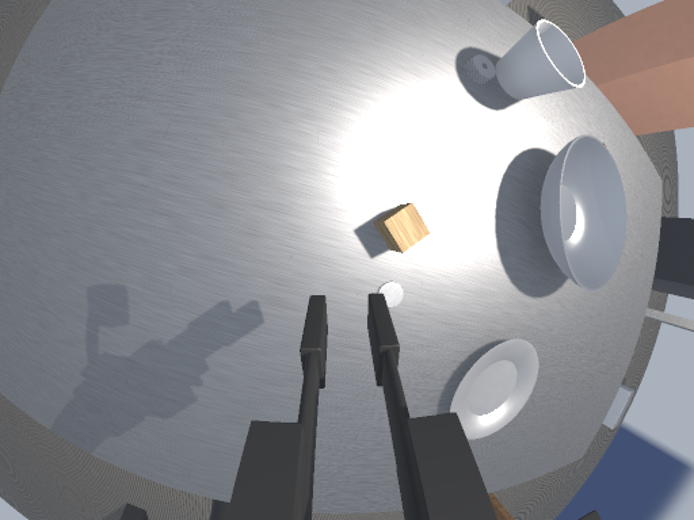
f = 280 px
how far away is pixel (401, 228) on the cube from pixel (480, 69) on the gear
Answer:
8.4 inches.
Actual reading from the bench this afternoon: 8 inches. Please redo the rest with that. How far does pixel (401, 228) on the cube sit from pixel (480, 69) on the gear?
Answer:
8 inches.
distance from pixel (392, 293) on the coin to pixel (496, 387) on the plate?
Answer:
7.9 inches.
